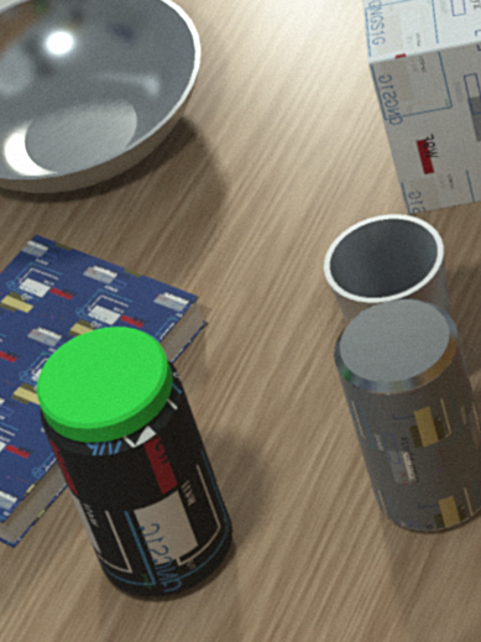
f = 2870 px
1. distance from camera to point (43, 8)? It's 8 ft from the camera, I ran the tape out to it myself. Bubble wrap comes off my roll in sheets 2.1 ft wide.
8 ft
